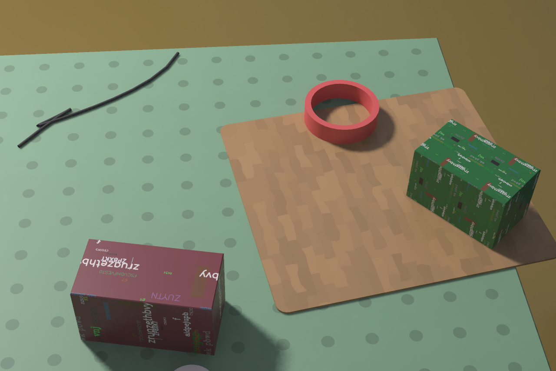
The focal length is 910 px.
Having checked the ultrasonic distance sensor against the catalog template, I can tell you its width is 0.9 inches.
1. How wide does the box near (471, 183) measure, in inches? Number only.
3.9
